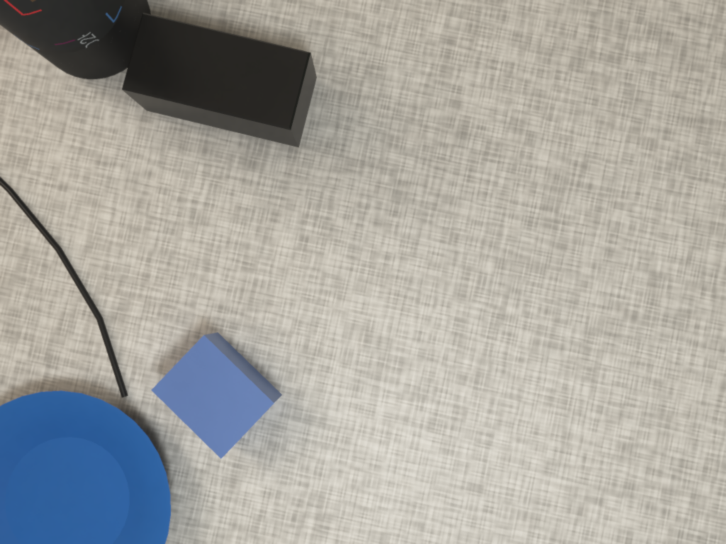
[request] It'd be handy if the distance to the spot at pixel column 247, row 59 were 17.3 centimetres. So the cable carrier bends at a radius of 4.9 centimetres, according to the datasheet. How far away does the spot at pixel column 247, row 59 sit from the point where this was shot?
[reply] The depth of the spot at pixel column 247, row 59 is 33.8 centimetres.
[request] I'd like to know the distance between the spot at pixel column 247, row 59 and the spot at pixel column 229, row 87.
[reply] The Euclidean distance from the spot at pixel column 247, row 59 to the spot at pixel column 229, row 87 measures 1.9 centimetres.
